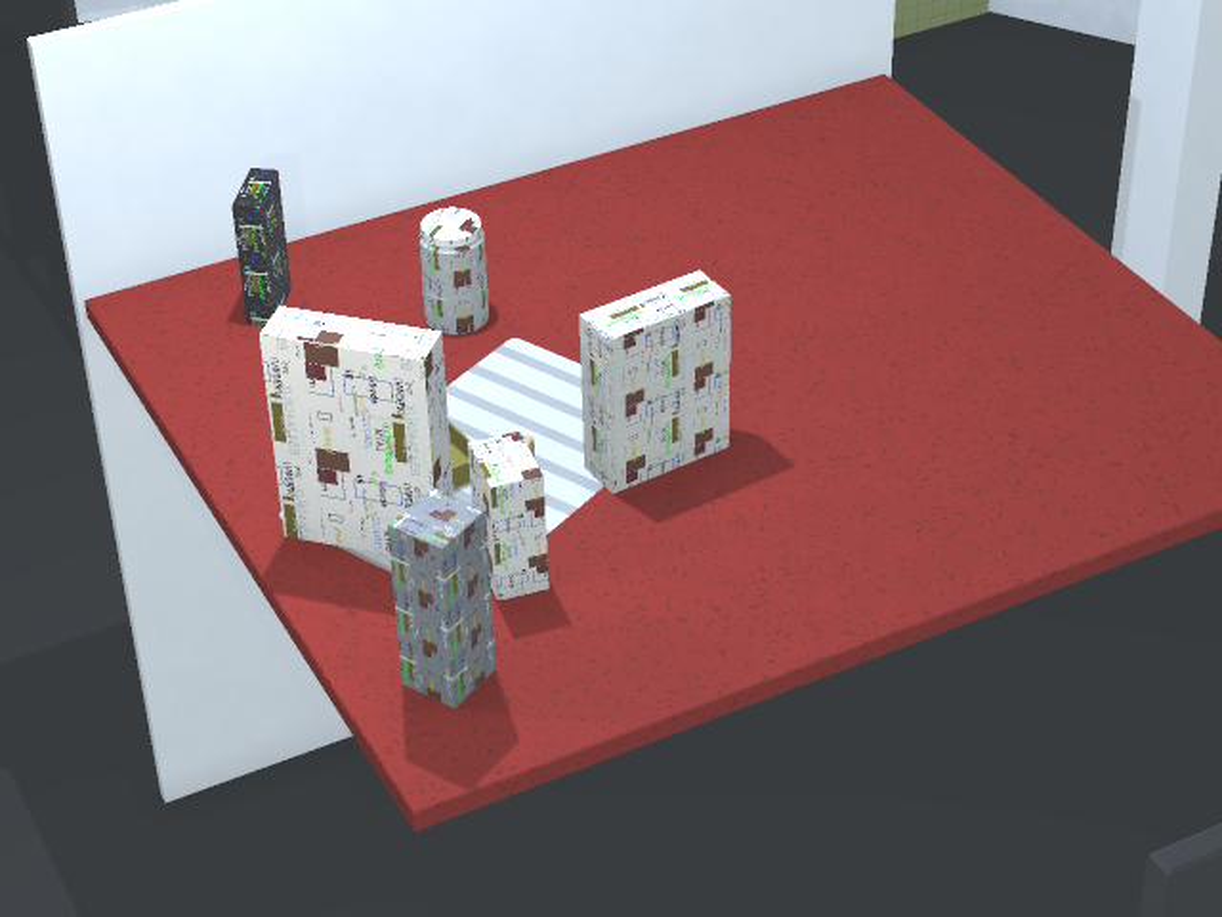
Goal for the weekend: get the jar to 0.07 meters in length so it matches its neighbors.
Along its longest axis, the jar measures 0.16 meters.
